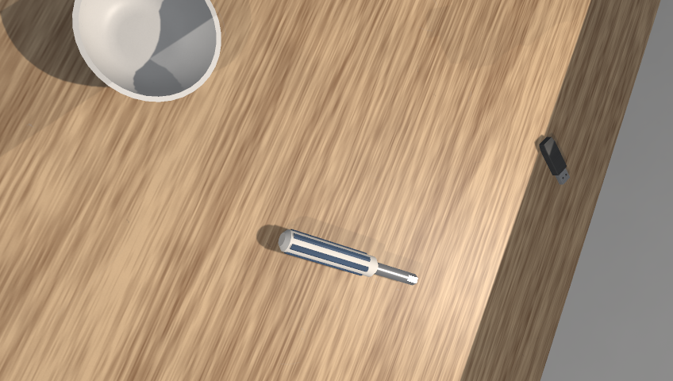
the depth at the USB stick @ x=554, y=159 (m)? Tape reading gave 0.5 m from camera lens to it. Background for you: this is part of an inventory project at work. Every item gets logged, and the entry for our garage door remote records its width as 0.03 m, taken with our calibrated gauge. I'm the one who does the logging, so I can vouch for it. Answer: 0.5
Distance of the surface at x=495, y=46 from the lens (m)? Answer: 0.47
